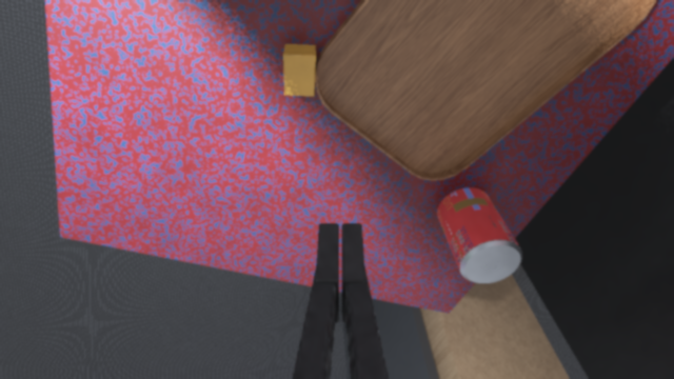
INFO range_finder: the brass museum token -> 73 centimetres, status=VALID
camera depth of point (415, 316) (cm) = 146.5
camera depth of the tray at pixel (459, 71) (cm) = 41.5
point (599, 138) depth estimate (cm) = 48.1
